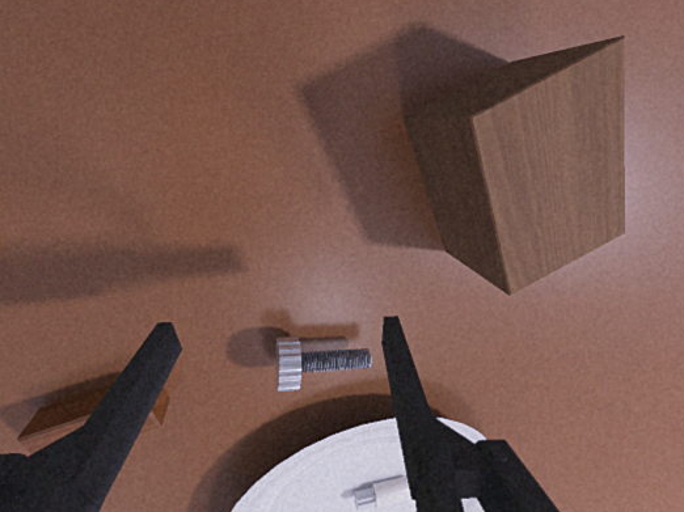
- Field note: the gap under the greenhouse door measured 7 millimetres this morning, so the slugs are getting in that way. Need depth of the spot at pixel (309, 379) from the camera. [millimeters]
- Its depth is about 204 millimetres.
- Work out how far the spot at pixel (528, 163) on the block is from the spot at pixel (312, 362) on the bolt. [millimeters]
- Roughly 140 millimetres in a straight line.
